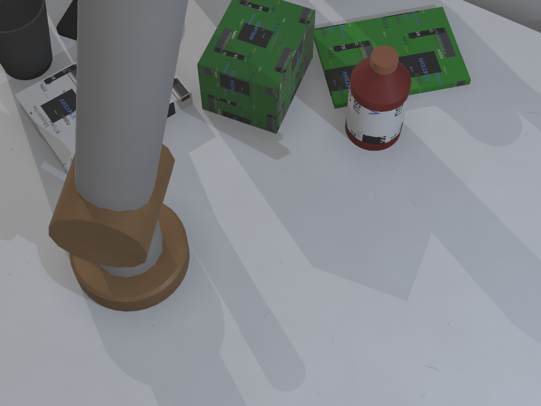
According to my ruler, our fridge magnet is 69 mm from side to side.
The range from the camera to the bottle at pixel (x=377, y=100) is 1047 mm.
